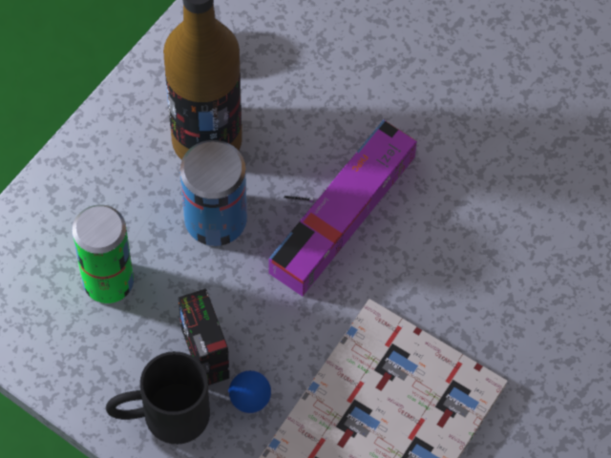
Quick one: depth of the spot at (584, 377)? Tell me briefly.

Somewhere near 7.2 ft.

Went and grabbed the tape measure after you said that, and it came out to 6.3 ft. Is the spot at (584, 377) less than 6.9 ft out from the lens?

yes

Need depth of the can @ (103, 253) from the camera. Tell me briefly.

Depth: 6 ft.

